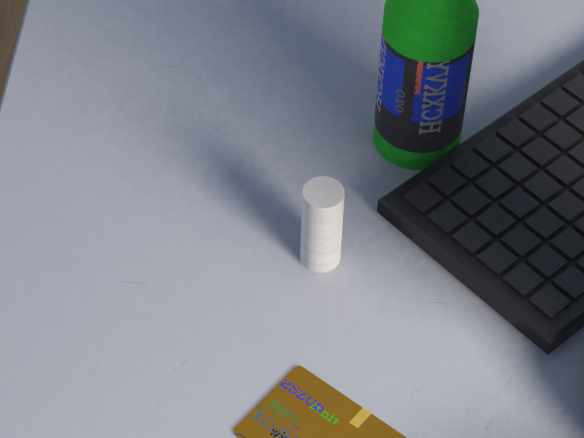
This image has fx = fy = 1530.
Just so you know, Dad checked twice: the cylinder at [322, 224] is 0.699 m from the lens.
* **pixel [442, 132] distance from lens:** 0.752 m
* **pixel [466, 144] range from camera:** 0.765 m
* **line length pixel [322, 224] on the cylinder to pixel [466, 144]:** 0.107 m
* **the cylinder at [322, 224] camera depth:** 0.699 m
